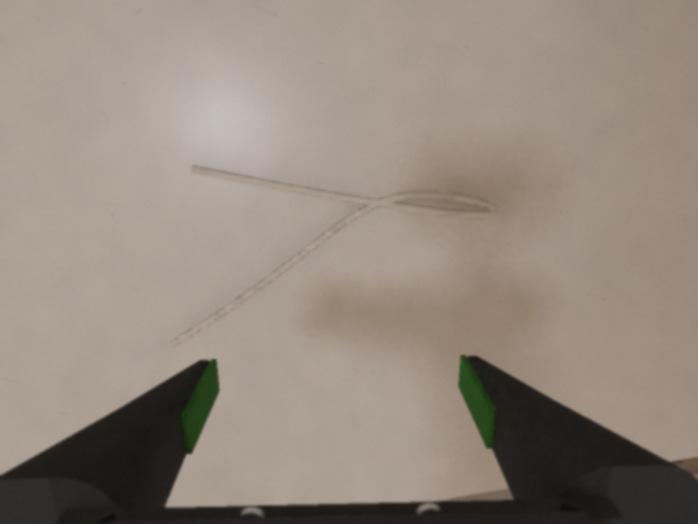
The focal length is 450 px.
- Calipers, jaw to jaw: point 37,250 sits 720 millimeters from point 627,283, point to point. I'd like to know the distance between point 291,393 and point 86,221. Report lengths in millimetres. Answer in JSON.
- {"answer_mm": 317}
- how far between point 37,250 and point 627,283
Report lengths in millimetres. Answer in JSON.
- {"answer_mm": 720}
